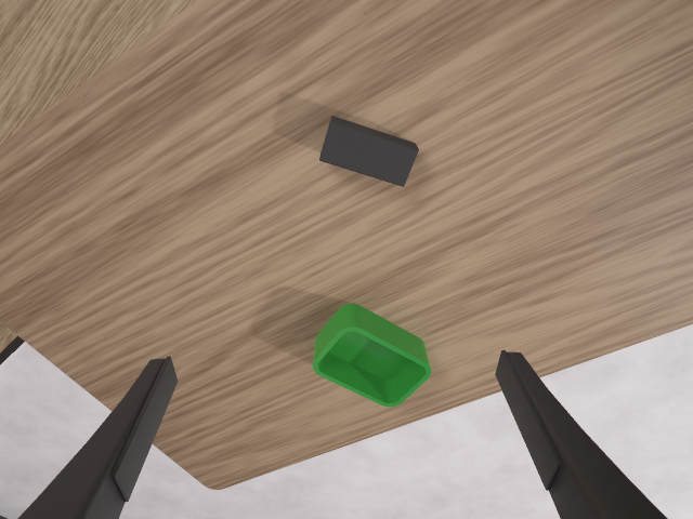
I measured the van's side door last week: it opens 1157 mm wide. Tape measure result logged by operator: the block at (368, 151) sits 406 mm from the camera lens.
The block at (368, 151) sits 406 mm from the camera.
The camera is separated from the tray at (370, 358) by 576 mm.
